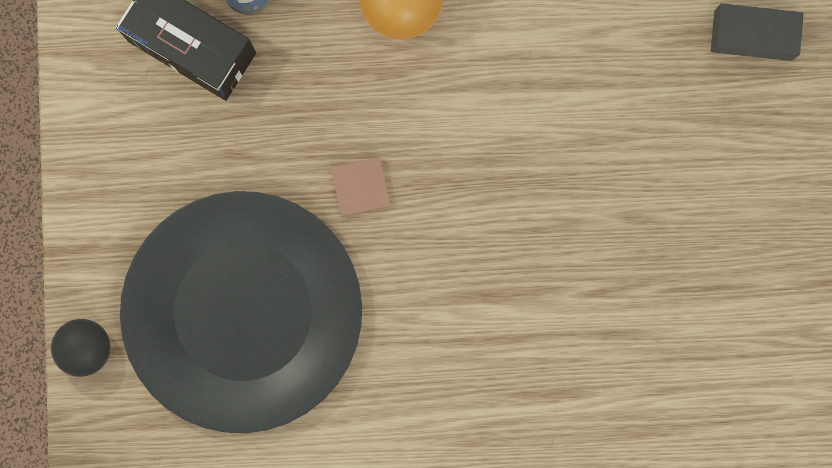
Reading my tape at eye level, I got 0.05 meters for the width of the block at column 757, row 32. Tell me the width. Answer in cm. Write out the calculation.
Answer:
Physical size = 5.0 cm (given)
So the width is 5.0 cm.
